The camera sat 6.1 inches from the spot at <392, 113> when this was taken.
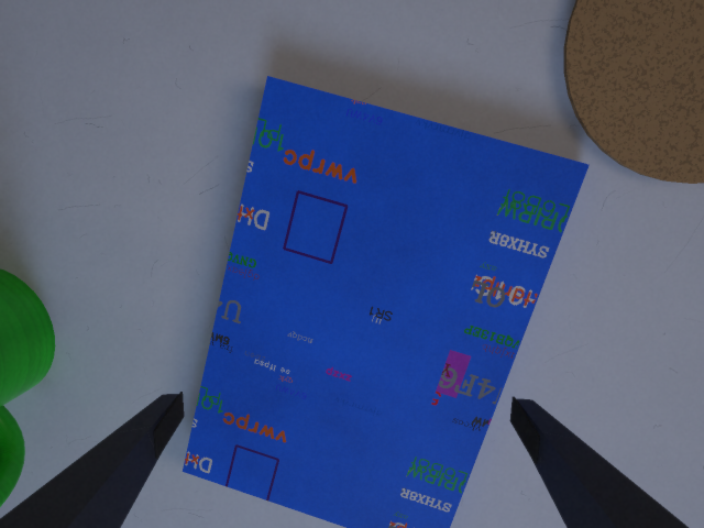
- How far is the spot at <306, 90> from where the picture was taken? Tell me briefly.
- 6.2 inches from the camera.
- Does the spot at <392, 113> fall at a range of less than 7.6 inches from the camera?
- Yes
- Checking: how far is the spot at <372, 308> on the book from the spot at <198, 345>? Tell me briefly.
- I get 2.8 inches.
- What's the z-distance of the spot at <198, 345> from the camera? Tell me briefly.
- 7.6 inches.
